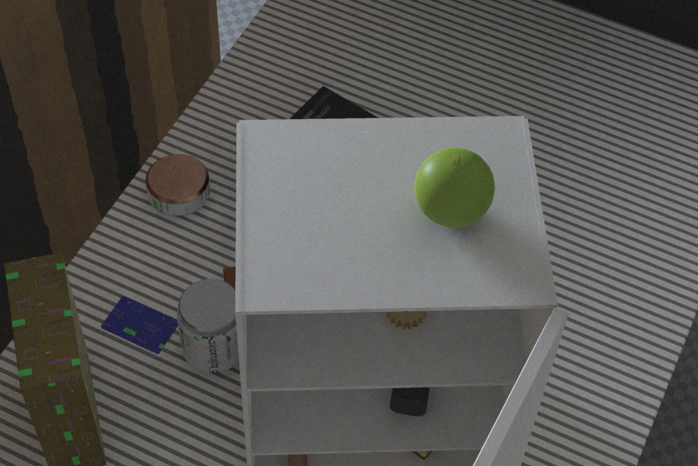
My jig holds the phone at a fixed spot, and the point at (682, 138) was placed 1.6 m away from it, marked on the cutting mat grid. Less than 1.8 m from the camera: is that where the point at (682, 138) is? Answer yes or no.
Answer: Yes.
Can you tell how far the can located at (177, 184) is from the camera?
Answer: 1.5 m.
